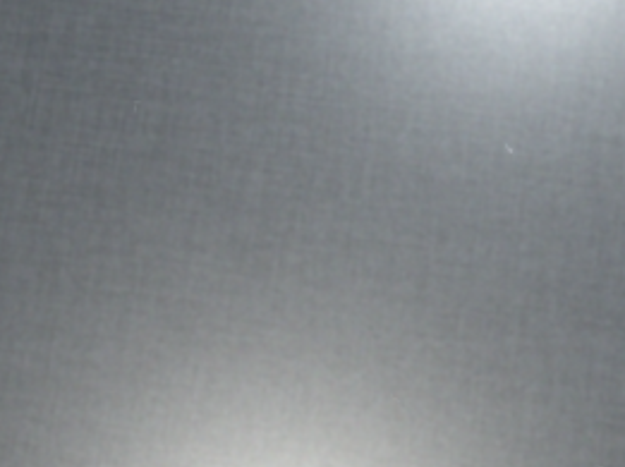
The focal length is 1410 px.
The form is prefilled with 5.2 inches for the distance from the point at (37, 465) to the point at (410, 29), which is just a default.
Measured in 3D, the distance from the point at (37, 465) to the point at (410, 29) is 5.8 inches.
